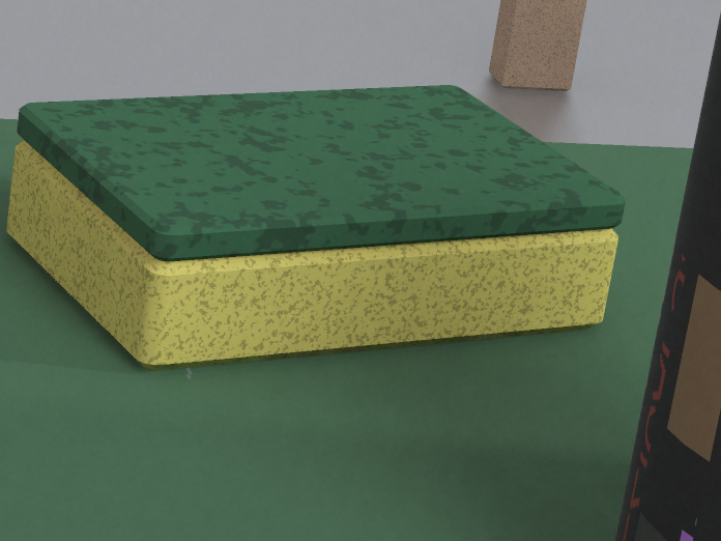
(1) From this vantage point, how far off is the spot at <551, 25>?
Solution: 126.1in
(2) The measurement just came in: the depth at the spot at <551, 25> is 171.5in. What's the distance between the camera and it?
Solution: 171.5in
